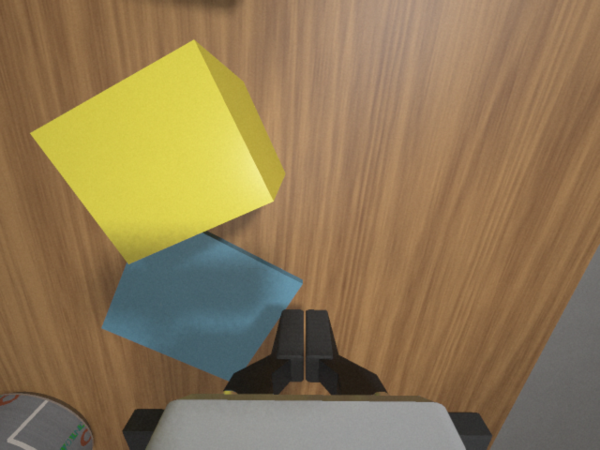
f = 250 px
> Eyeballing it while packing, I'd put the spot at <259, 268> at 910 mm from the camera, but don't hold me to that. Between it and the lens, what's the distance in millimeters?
127 mm
